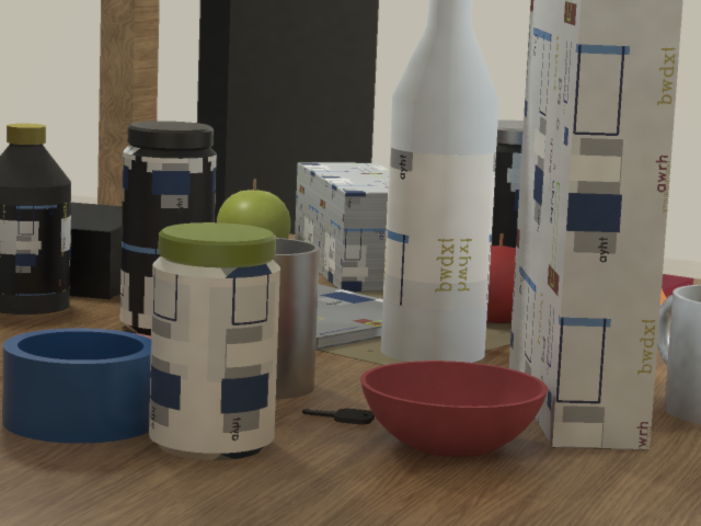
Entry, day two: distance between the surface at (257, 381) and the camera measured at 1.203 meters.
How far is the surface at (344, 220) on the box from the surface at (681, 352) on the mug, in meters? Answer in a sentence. I get 0.486 meters.
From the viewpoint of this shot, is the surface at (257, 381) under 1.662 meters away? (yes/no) Yes.
